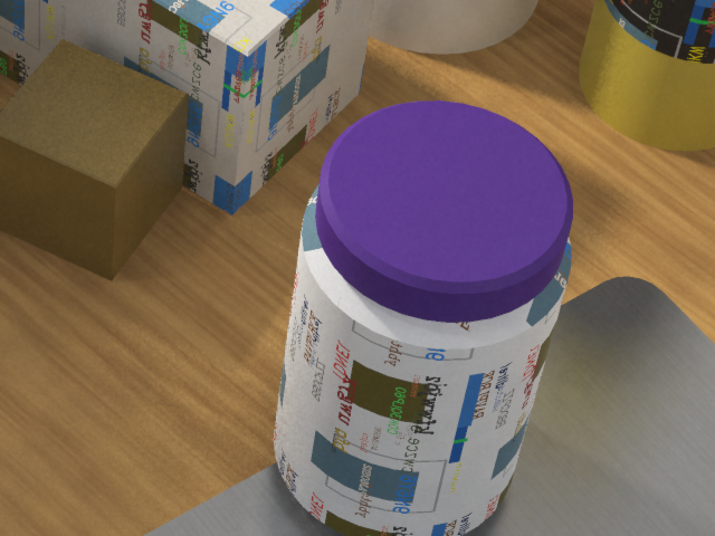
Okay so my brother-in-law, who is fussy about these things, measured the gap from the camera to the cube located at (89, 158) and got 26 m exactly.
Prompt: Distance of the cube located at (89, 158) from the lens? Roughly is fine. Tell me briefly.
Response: Roughly 26 in. The 26 m figure must have the wrong number or unit.

